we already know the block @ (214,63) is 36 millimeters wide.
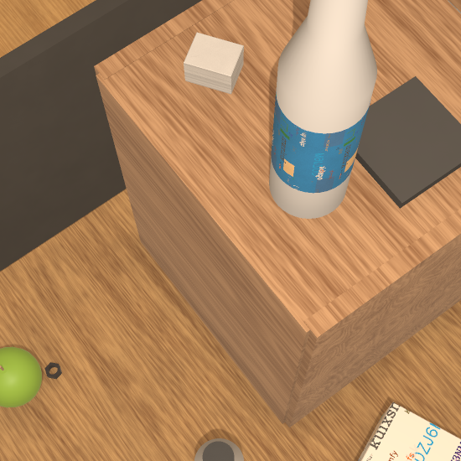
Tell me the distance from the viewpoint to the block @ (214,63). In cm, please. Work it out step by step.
Actual span = 3.6 cm (from the question)
Endpoints: (187, 55), (239, 70)
Apparent span = √((239 − 187)² + (70 − 55)²) = 54 px
Focal length ≈ 790 px
Depth = focal length × actual span / apparent span = 790 × 3.6 / 54 = 52.7 cm
